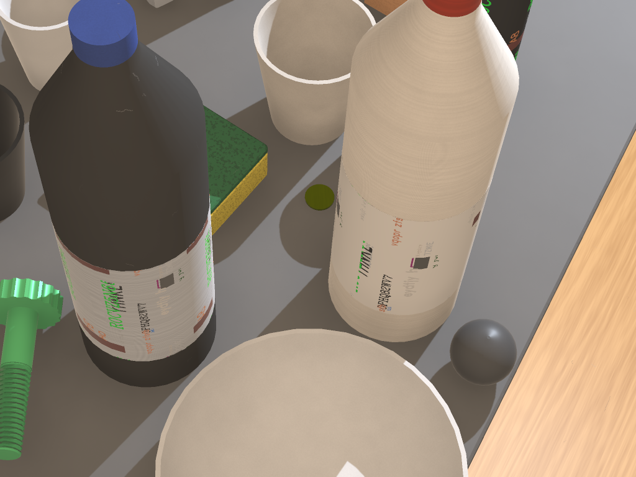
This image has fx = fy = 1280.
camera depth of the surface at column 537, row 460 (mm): 1762
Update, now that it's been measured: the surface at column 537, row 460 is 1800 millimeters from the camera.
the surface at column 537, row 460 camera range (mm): 1800
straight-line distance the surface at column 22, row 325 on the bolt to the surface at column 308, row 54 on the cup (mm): 294
